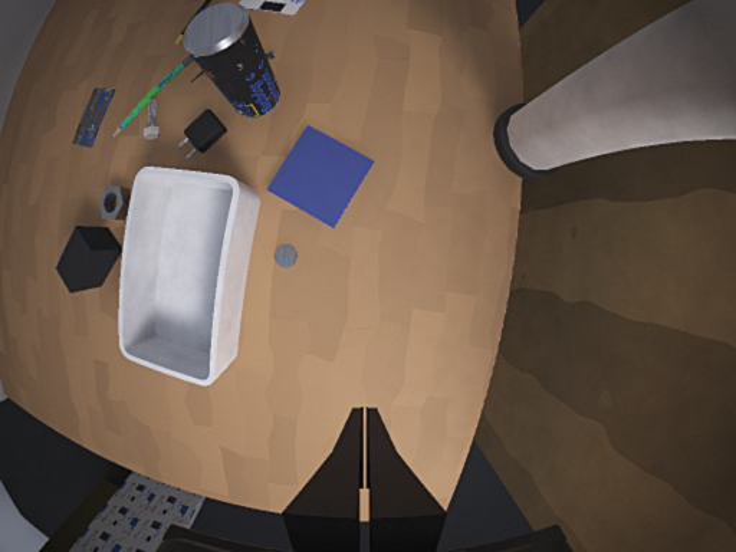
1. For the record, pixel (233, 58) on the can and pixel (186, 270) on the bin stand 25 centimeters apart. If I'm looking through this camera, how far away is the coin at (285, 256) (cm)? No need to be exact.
34 centimeters
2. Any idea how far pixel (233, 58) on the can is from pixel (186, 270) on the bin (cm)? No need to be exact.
25 centimeters
